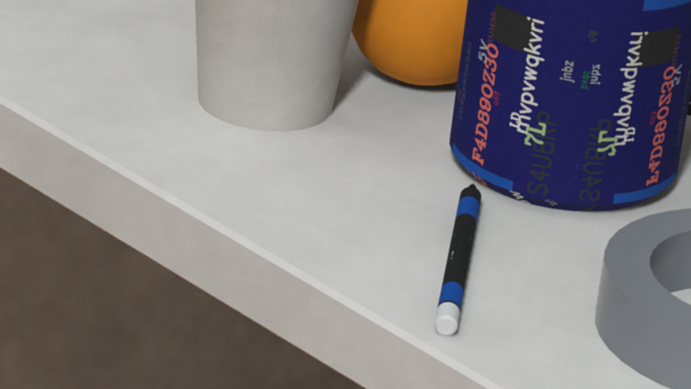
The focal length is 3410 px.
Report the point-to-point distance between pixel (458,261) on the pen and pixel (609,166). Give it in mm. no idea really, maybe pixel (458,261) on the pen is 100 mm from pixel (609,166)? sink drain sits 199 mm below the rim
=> 87
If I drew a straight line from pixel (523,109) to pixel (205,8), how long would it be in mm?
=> 132
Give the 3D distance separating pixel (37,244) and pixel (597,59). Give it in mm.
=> 799
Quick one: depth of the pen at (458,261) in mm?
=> 1207
